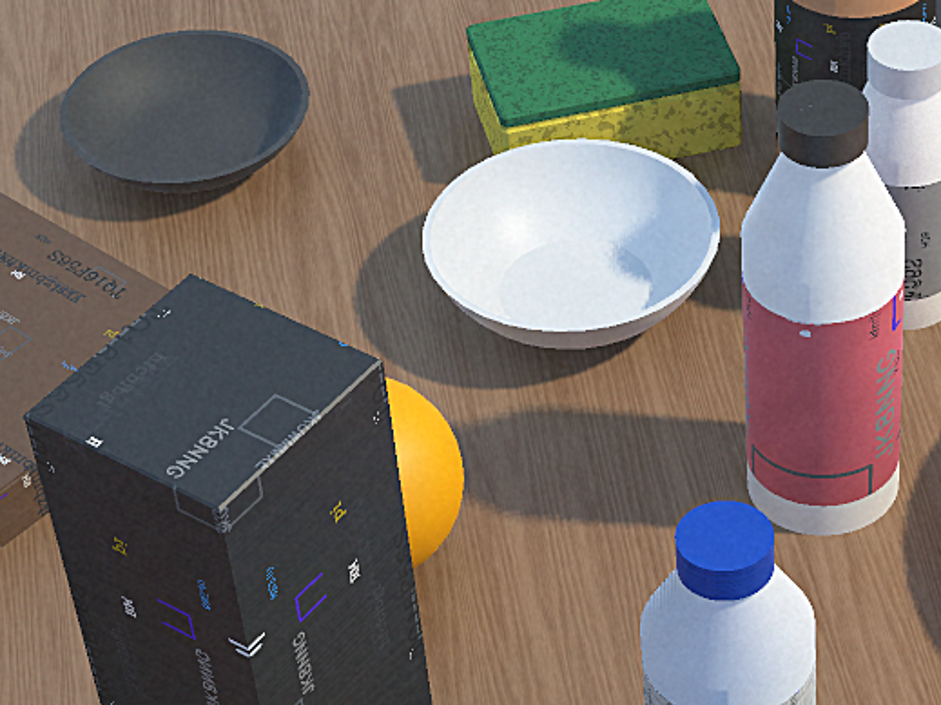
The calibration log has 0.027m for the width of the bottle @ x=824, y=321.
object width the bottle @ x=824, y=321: 0.027m.
